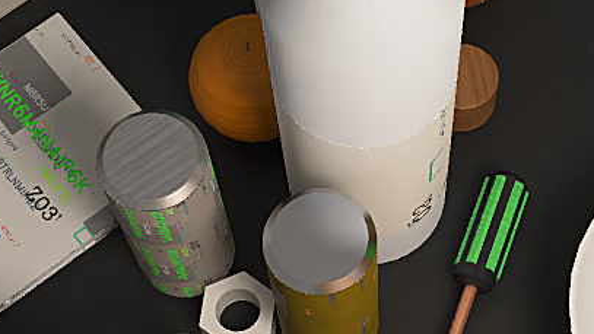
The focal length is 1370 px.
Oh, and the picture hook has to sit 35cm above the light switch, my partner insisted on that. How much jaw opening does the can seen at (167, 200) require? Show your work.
Depth: about 66.1 cm
Edge pixels: (122, 225), (215, 180)
Size in the image = sqrt((215 - 122)^2 + (225 - 180)^2) = 103 px
Real size = depth * size in the image / focal length = 66.1 * 103 / 1370 = 5.0 cm
